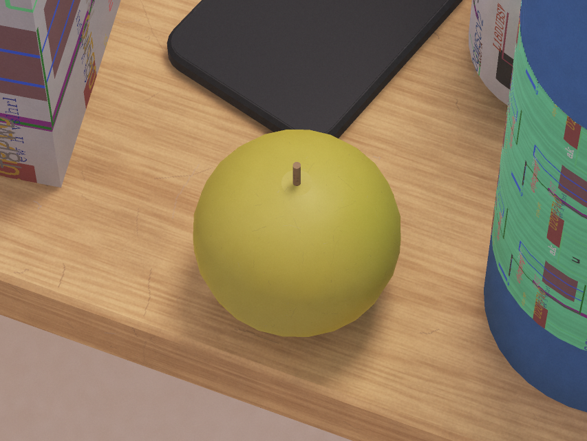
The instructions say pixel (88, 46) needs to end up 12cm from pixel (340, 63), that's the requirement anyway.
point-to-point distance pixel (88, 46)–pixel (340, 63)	9cm.
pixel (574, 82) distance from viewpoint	64cm.
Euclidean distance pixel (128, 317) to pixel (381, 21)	14cm.
